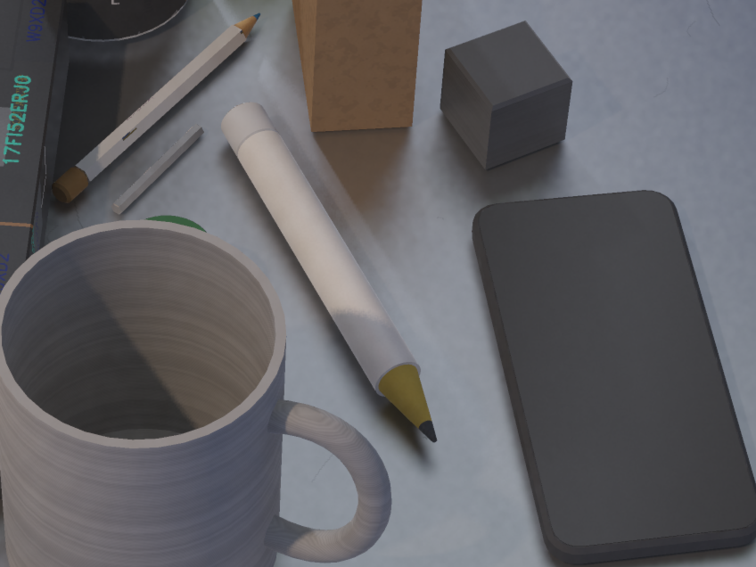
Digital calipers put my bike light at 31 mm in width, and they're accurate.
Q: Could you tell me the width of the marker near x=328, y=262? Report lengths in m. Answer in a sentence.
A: The marker near x=328, y=262 has a width of 0.016 metres.
